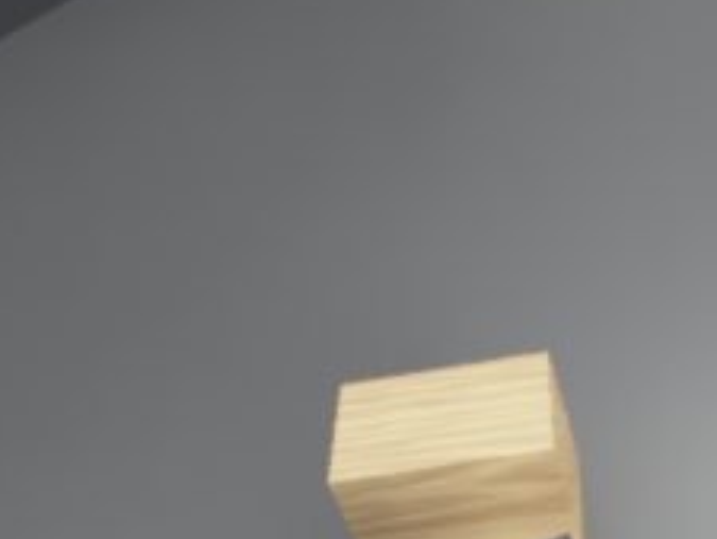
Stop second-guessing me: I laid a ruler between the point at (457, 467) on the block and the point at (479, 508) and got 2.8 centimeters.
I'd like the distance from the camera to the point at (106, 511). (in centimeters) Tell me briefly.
65.1 centimeters.

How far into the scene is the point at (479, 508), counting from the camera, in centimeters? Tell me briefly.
The depth is 52.5 centimeters.

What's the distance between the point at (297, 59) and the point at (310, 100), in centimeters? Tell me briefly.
It comes to 6.5 centimeters.

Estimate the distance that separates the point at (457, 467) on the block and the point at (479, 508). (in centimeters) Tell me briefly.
2.8 centimeters

